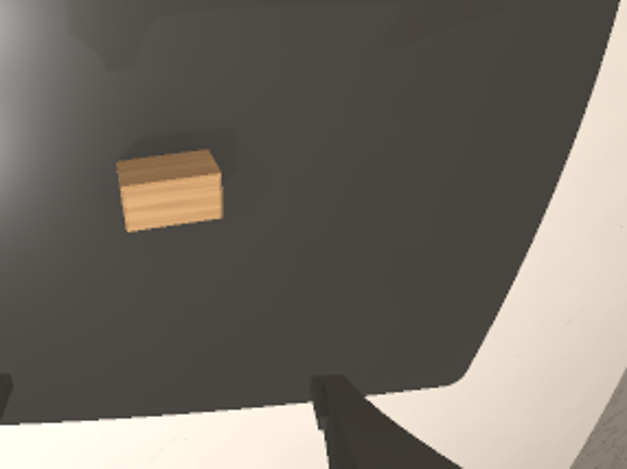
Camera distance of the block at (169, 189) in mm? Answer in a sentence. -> That's 213 mm.
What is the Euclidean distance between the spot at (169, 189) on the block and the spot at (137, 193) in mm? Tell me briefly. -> Looks like 13 mm.
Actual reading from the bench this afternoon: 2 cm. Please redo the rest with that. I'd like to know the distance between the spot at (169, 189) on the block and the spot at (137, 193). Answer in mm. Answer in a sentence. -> No need to estimate: it's 20 mm.
